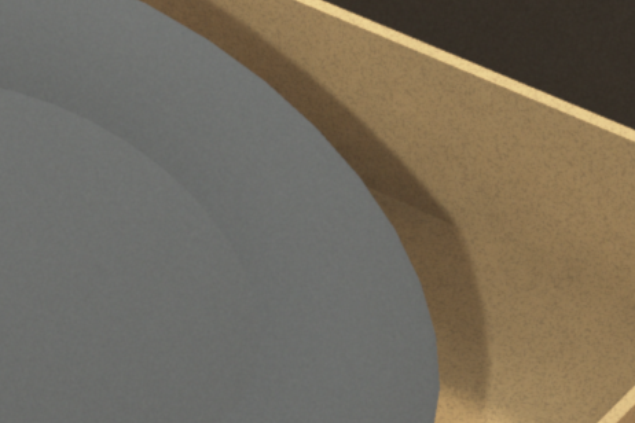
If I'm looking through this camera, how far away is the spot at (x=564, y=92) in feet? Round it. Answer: 6
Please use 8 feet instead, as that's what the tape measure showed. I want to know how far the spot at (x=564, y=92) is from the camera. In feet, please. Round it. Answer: 8
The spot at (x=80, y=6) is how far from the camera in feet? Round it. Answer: 6
